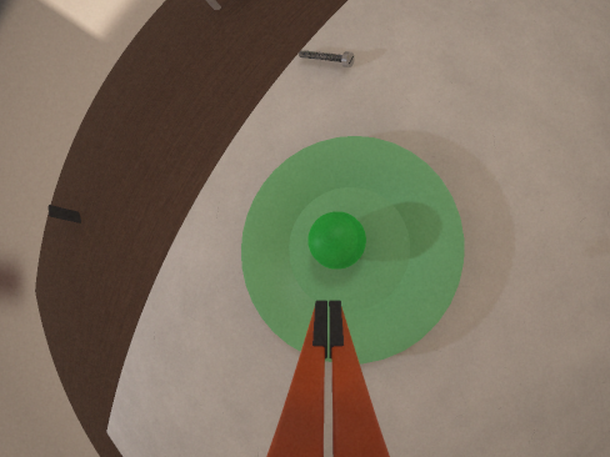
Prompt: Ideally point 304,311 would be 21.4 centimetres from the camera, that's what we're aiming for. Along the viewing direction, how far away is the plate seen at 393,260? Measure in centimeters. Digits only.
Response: 16.7

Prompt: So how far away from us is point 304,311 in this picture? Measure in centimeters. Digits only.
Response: 18.2

